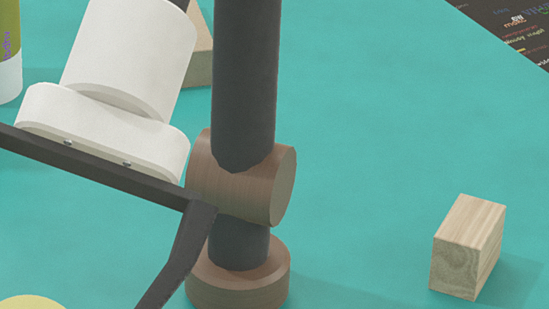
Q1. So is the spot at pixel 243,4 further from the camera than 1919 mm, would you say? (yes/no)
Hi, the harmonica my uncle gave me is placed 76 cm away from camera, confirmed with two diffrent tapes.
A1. No.

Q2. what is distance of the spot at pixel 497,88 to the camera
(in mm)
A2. 1632

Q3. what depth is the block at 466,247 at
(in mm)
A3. 1373

